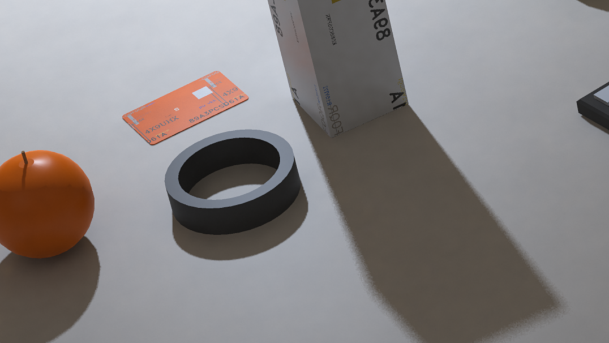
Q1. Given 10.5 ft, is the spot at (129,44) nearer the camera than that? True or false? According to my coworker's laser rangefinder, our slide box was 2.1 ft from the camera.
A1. true

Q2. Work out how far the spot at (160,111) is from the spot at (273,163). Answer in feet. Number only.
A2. 0.4

